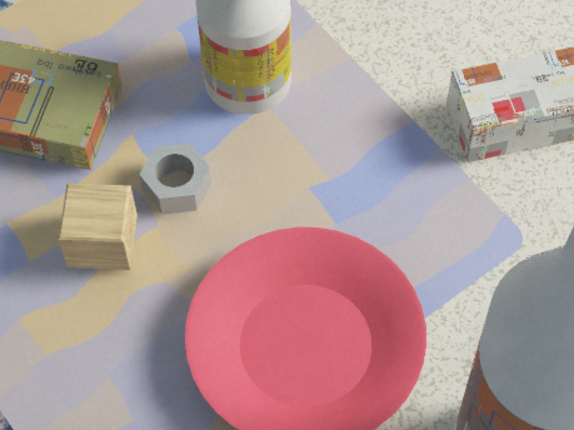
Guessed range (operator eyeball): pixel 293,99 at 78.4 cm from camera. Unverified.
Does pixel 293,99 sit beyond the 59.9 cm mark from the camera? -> yep
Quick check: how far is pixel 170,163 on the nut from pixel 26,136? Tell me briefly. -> 9.2 cm or so.
